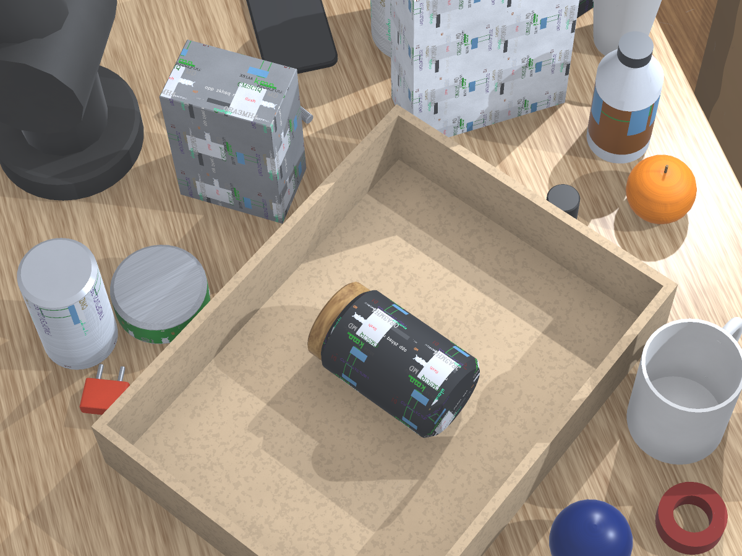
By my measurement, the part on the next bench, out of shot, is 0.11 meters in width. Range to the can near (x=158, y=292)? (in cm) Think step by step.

Physical span ≈ 8.8 cm
Endpoints: (122, 327), (191, 254)
Span in the image = √((191 - 122)² + (327 - 254)²) = 100 px
Focal length ≈ 1700 px
Distance from the camera = focal length · physical span / span in the image = 1700 · 8.8 / 100 = 149.6 cm
